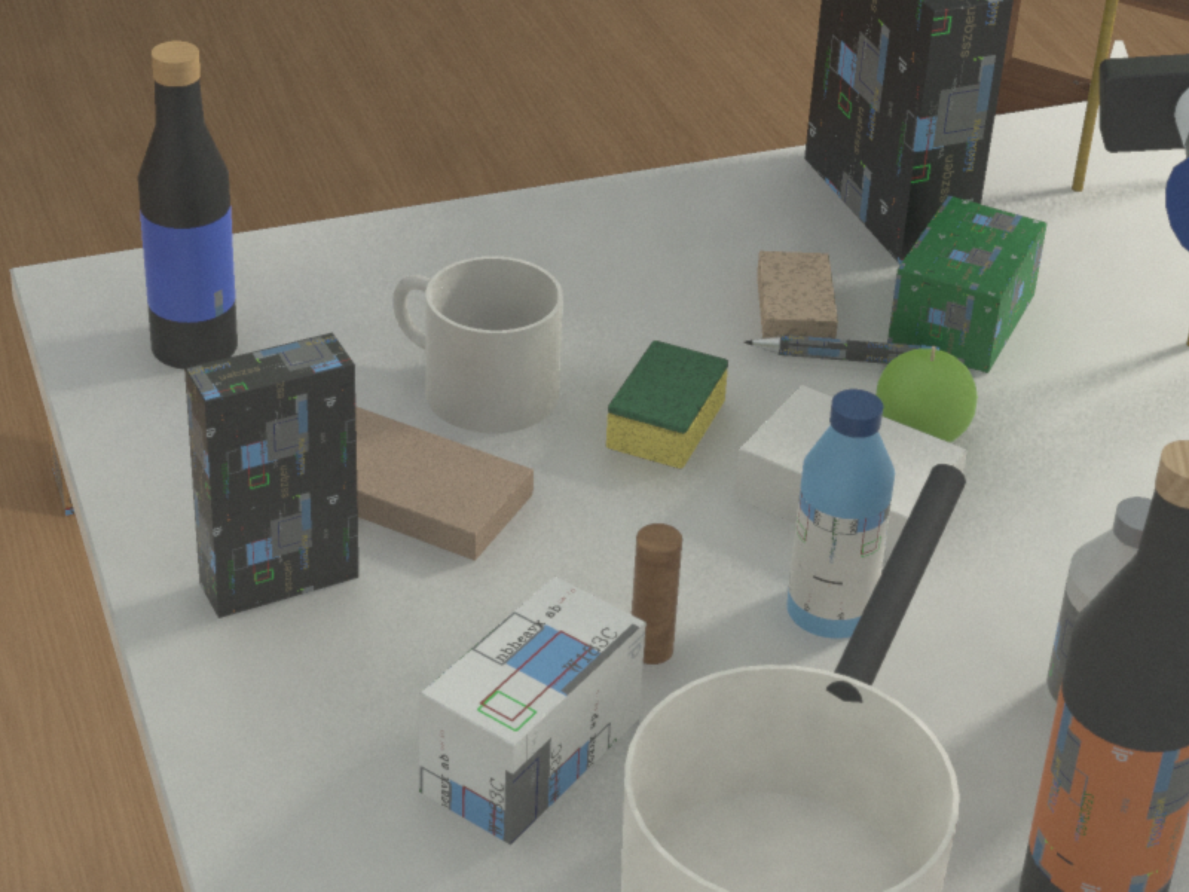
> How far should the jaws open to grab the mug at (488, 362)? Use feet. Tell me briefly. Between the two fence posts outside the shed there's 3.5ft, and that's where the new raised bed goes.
Looks like 0.3ft.
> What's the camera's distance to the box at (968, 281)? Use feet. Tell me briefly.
It's about 5.4ft away.
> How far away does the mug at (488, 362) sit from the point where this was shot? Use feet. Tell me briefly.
5ft.
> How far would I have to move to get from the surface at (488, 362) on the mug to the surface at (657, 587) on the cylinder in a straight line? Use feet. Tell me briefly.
Just about 0.8ft.
